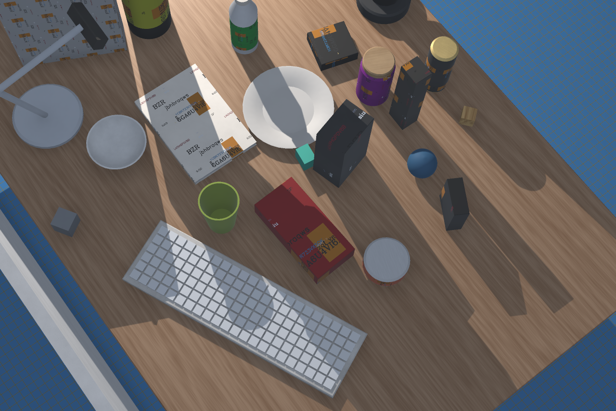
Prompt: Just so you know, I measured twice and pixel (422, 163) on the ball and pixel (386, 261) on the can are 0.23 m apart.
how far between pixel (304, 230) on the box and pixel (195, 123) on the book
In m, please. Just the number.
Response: 0.35

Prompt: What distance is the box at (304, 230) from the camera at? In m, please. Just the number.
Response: 2.03

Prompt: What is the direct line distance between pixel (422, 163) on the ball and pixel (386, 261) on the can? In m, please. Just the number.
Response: 0.23

